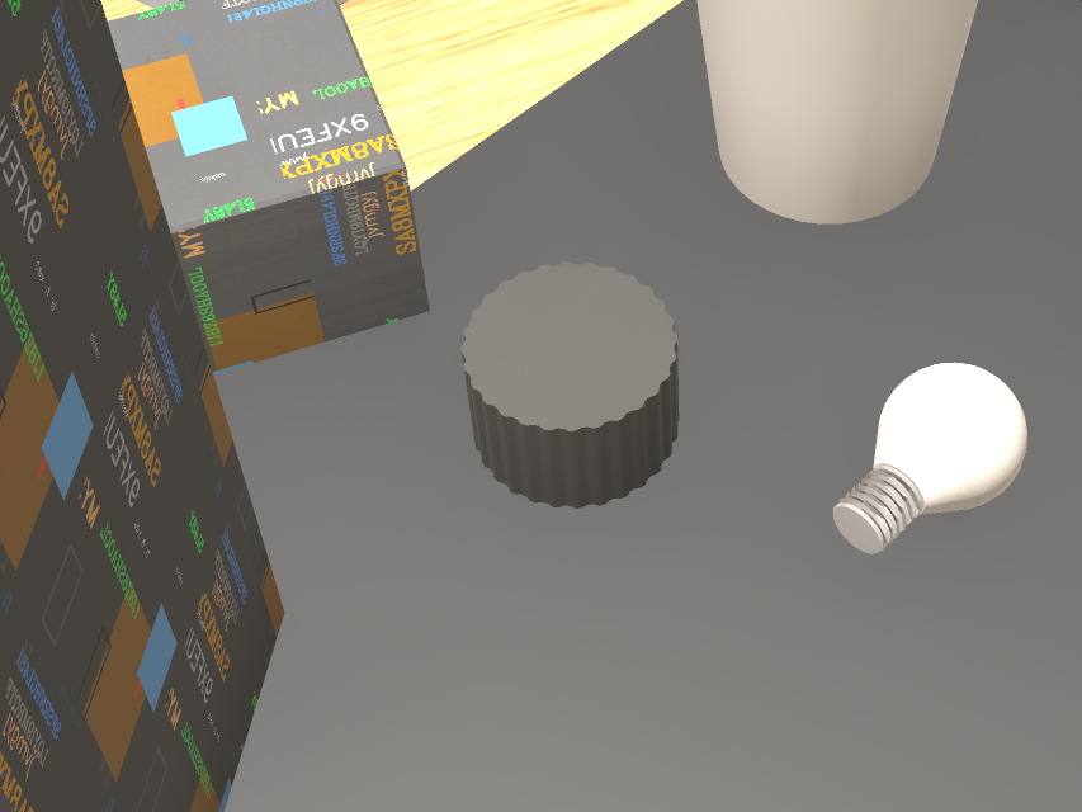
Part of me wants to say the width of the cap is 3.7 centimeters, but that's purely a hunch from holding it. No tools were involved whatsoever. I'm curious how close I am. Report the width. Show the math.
Distance from the camera ≈ 39.7 cm
Edges: (468, 400), (677, 369)
Apparent size = √((677 - 468)² + (400 - 369)²) = 211 px
Focal length ≈ 2150 px
Actual size = distance from the camera × apparent size / focal length = 39.7 × 211 / 2150 = 3.9 cm
